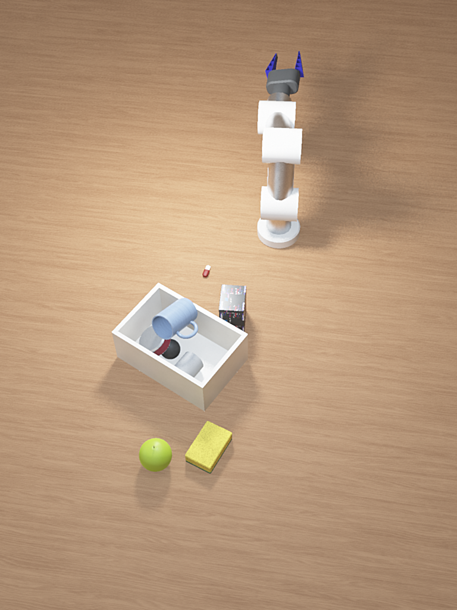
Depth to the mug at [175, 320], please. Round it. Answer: approx. 8 feet
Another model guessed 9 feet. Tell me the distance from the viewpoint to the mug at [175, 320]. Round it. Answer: approx. 8 feet
